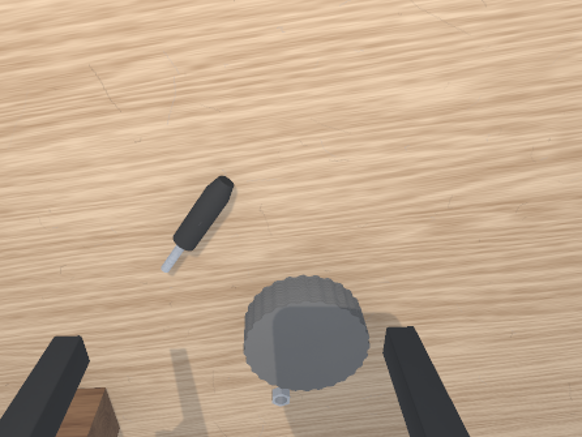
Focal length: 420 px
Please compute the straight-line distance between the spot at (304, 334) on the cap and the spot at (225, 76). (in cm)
11.5

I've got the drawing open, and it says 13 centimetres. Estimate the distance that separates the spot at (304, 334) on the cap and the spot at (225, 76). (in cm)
13

